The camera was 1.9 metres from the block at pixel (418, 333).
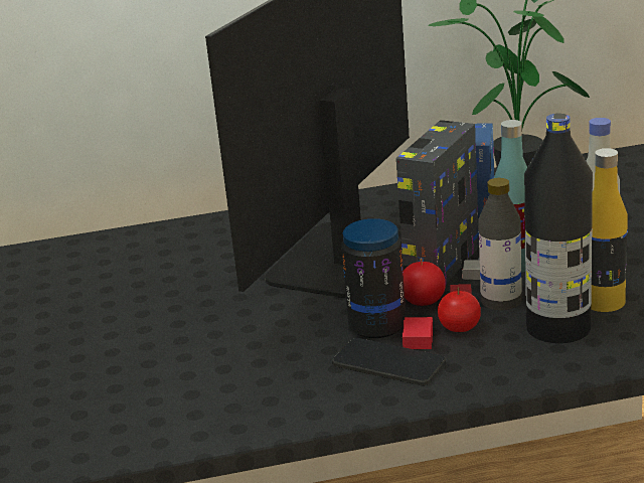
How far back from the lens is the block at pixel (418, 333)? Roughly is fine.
1.9 metres
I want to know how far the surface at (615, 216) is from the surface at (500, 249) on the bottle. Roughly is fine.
0.2 metres
